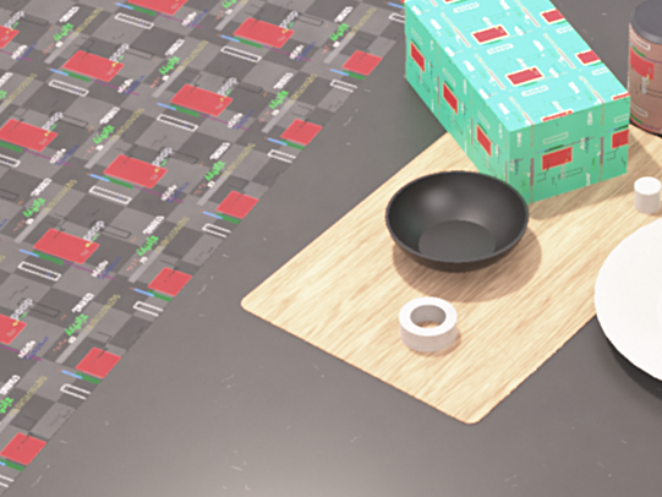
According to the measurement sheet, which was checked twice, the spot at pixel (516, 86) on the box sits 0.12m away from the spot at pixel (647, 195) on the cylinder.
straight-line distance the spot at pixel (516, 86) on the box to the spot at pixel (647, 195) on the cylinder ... 0.12m
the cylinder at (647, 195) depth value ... 2.32m
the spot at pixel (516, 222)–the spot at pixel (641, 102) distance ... 0.15m
